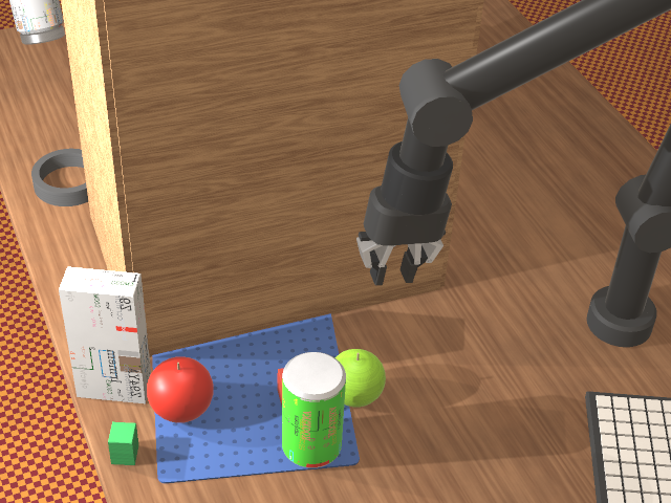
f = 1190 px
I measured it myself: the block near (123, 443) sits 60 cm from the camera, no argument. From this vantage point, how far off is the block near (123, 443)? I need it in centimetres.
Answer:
60 cm
